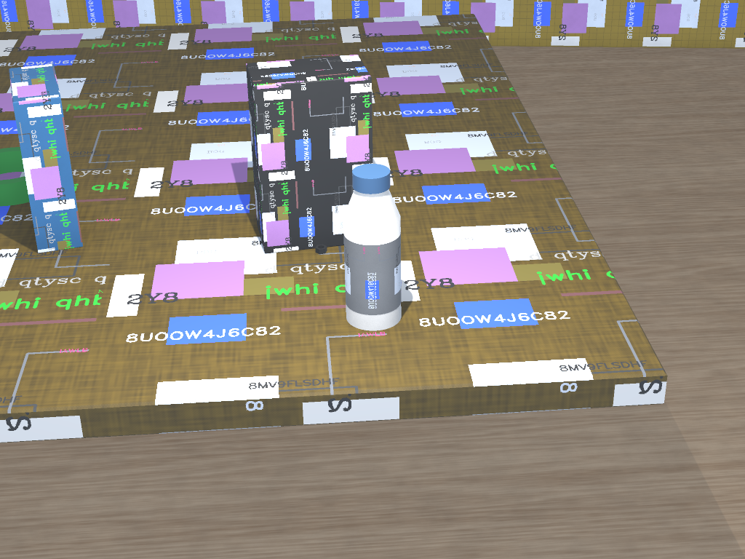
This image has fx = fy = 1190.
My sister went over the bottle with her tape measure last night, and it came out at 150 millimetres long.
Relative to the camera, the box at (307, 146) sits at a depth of 1157 millimetres.
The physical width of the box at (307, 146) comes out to 117 millimetres.
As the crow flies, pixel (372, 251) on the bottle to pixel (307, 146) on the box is 176 millimetres.
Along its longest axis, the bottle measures 150 millimetres.
